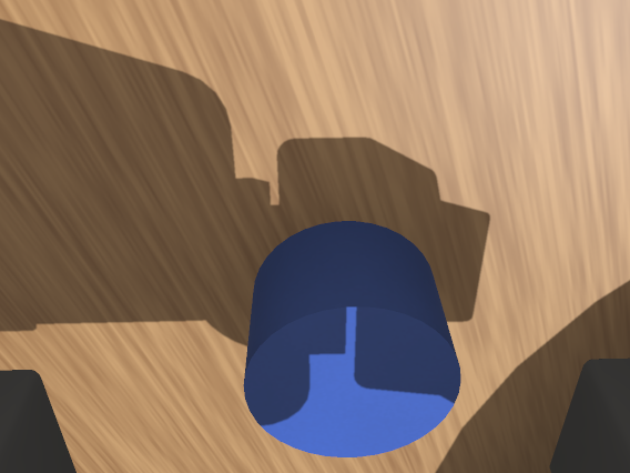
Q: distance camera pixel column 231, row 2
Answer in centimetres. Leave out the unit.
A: 8.5
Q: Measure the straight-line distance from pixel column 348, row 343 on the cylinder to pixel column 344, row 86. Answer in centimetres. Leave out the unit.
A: 3.9
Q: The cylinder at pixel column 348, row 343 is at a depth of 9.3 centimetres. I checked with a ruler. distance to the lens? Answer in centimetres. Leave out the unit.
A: 9.3
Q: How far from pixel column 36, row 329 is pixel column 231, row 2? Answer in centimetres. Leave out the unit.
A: 7.5
